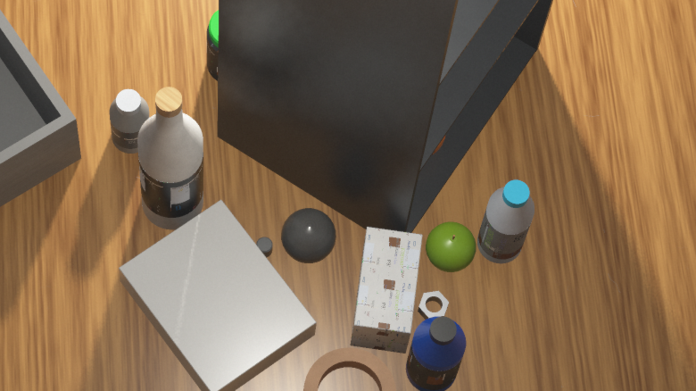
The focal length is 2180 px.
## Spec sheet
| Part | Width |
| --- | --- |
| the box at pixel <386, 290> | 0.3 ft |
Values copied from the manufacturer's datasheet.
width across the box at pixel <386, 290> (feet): 0.3
